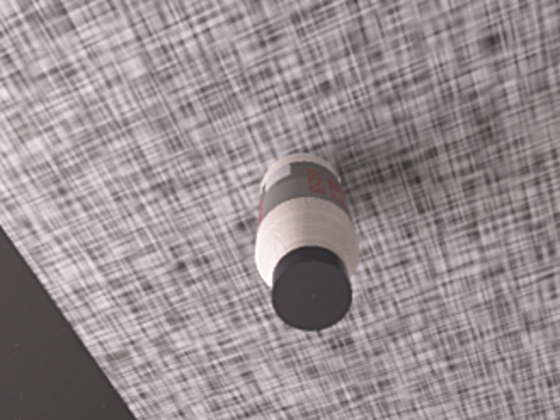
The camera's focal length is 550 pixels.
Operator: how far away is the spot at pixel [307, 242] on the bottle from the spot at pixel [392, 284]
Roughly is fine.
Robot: approx. 13 centimeters
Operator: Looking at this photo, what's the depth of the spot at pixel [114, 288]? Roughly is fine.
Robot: approx. 33 centimeters
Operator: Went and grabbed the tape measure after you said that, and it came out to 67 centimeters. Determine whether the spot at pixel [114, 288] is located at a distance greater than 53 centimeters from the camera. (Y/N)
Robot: Y
